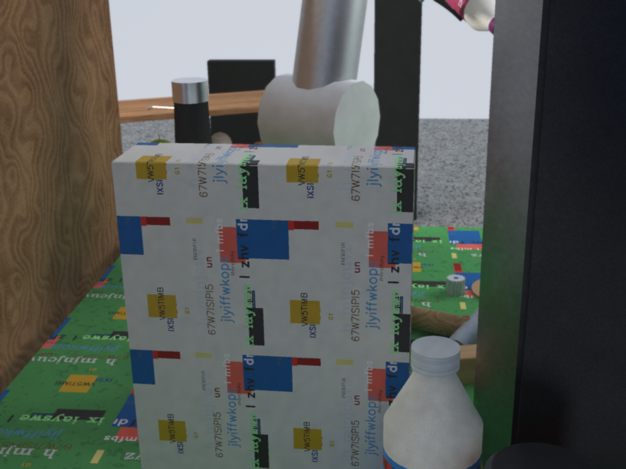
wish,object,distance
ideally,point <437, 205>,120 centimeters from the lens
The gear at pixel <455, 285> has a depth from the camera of 101.1 centimeters.
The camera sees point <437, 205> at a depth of 354.8 centimeters.
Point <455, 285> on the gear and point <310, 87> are 29.2 centimeters apart.
